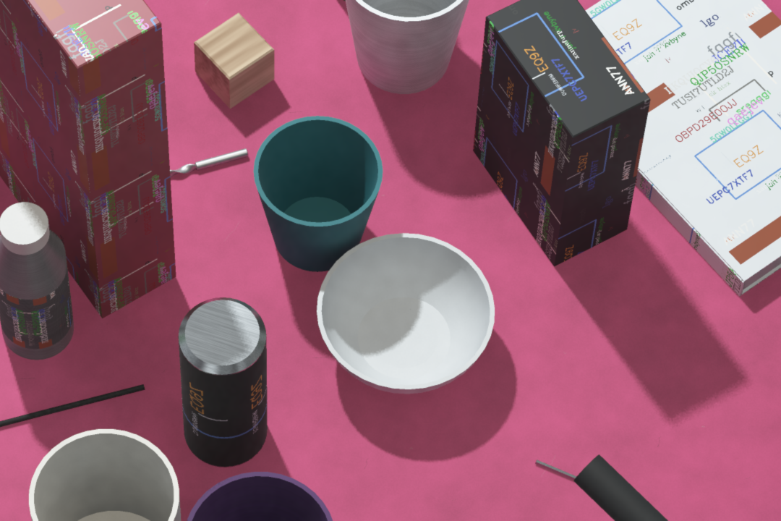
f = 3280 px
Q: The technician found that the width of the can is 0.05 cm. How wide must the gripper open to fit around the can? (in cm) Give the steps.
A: 0.05 cm can't be right, so I'll go by the picture.
Depth ~ 200.0 cm
Endpoints: (180, 382), (266, 381)
Size in the image = sqrt((266 - 180)**2 + (382 - 381)**2) = 86 px
Physical size = depth * size in the image / focal length = 200.0 * 86 / 3280 = 5.2 cm
